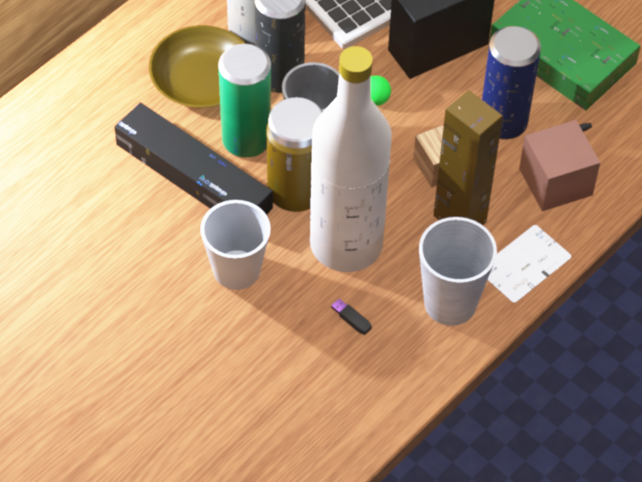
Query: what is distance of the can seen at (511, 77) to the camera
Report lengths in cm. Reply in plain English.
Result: Around 205 centimeters.
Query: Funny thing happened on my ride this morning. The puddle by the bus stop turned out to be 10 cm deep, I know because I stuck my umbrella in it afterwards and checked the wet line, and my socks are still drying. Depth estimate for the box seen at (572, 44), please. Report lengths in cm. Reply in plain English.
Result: The depth is 218 centimeters.
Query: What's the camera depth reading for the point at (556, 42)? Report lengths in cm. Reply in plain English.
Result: 218 centimeters or so.
